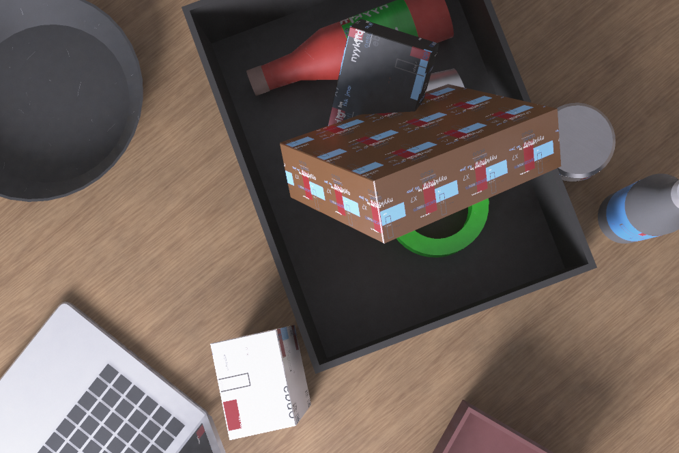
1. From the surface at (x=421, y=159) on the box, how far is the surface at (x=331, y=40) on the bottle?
The distance is about 272 mm.
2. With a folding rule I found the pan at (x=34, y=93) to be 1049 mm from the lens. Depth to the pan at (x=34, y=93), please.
1049 mm.
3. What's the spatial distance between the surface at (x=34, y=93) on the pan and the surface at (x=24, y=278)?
It comes to 214 mm.
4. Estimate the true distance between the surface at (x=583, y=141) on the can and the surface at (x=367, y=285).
I get 289 mm.
